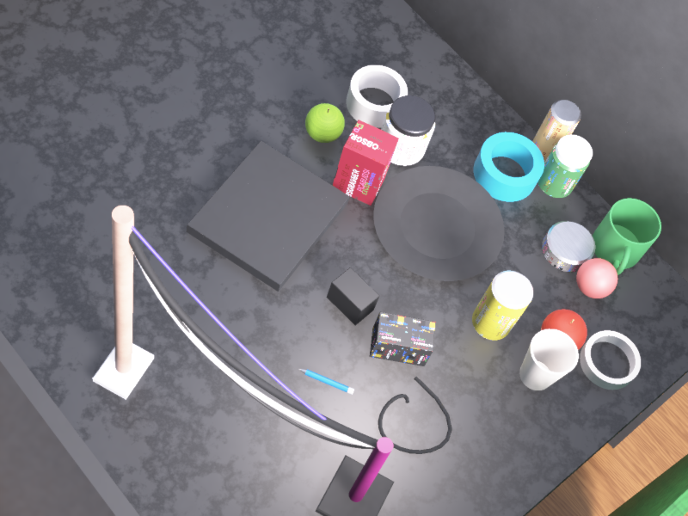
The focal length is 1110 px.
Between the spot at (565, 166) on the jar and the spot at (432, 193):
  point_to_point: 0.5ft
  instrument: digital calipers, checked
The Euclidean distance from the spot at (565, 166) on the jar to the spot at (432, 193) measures 0.5ft.
